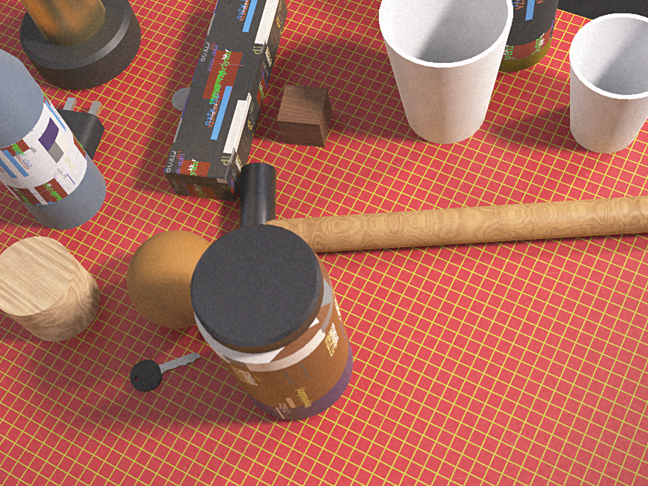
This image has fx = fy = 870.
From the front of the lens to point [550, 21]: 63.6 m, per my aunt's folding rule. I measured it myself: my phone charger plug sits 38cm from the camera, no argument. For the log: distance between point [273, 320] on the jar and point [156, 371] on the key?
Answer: 18.1cm
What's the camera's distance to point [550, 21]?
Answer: It looks closer to 63.6cm, so I'd double-check that 63.6 m.
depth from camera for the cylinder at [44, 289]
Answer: 58cm
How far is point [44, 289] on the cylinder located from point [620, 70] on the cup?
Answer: 42.7cm
